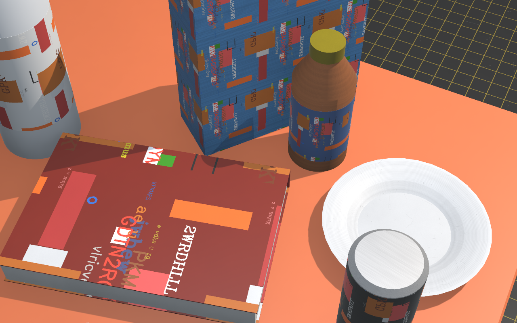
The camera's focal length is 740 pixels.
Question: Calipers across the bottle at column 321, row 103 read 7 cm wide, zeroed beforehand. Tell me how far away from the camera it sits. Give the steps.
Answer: Real size = 7.0 cm, as given
Edge pixels: (290, 98), (353, 102)
Apparent size = sqrt((353 - 290)**2 + (102 - 98)**2) = 63 px
Distance = focal length * real size / apparent size = 740 * 7.0 / 63 = 82.2 cm
